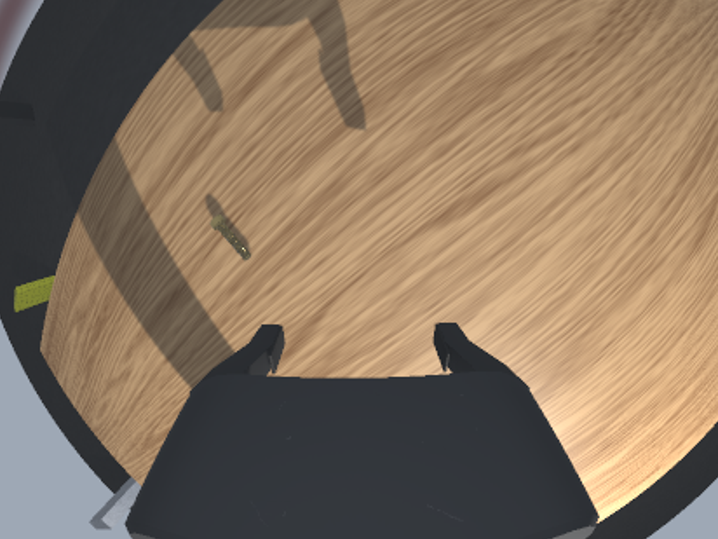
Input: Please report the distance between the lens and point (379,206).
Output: 21.3 cm
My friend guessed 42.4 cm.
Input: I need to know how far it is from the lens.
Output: 21.3 cm
